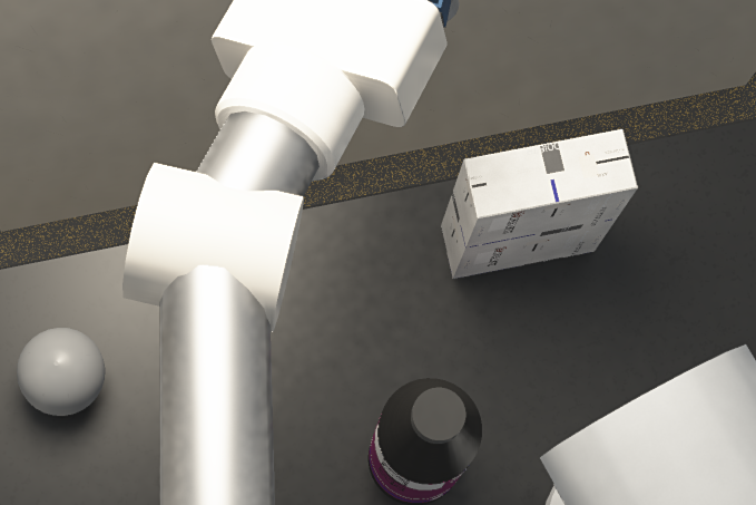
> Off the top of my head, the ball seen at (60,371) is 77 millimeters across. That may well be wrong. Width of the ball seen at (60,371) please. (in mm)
56
